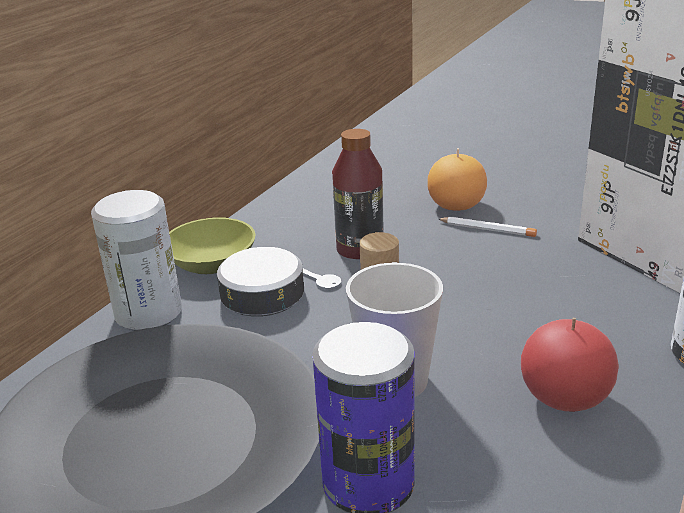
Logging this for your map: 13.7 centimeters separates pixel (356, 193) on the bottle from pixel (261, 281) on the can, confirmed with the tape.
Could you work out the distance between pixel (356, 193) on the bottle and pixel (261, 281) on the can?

13.7 centimeters

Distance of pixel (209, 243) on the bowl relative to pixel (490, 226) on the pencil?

30.4 centimeters

